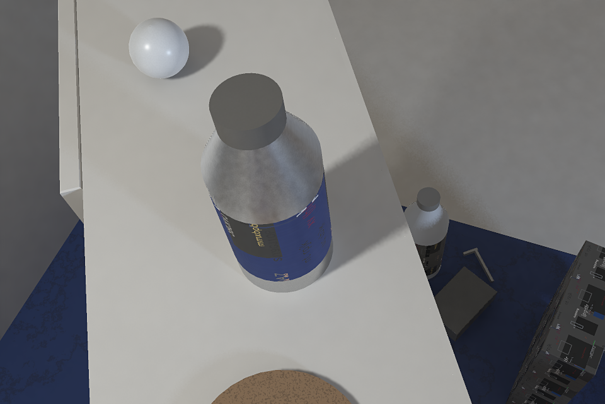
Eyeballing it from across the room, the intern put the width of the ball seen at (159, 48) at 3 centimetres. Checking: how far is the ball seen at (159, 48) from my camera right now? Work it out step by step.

Actual size ≈ 3.8 cm
Endpoints: (129, 47), (188, 47)
Apparent size = 188 − 129 = 59 px
Focal length ≈ 640 px
Depth = focal length × actual size ÷ apparent size = 640 × 3.8 ÷ 59 = 41.2 cm
